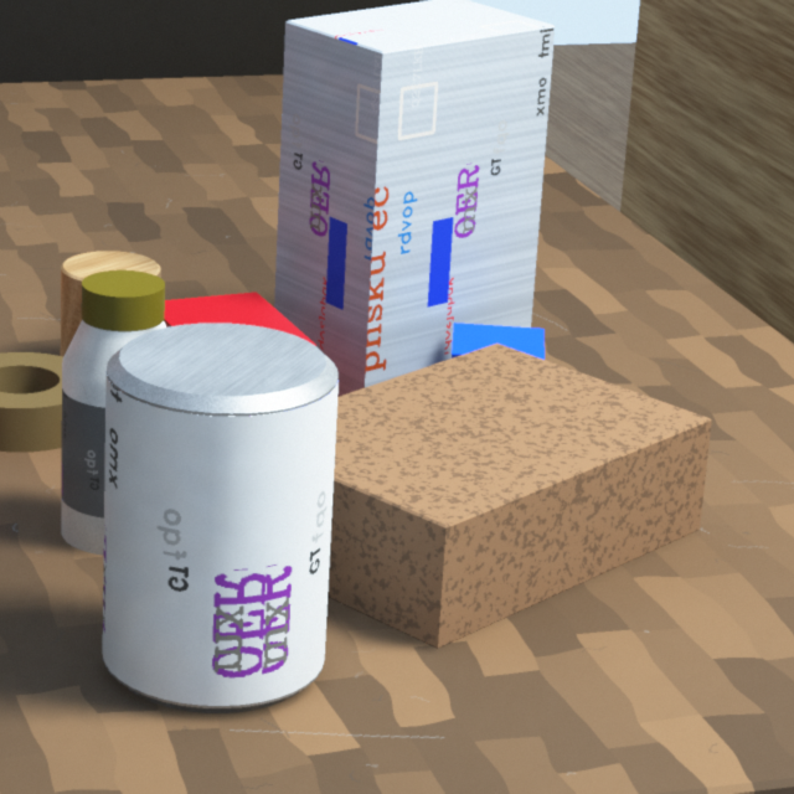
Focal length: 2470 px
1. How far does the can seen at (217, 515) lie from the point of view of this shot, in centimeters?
76.5 cm
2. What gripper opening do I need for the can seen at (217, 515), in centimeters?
7.2 cm
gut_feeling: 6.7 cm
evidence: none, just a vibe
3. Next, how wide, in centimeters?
7.2 cm
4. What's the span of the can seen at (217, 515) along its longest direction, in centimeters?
12.6 cm
